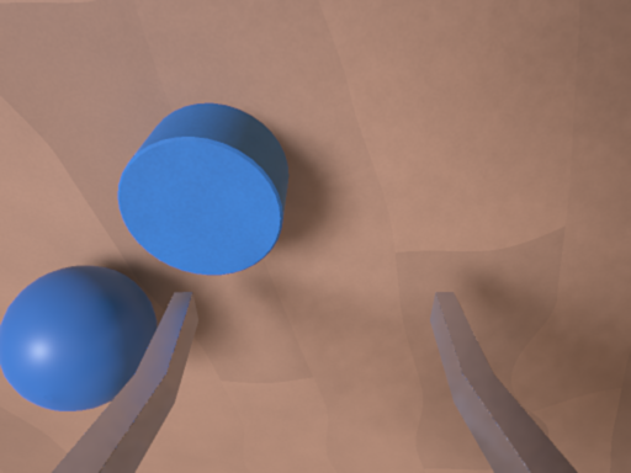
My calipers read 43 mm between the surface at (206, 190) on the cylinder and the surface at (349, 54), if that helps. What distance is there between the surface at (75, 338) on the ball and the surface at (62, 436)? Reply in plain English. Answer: 116 mm
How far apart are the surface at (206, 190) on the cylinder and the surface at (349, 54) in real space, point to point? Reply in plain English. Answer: Straight line: 43 mm.
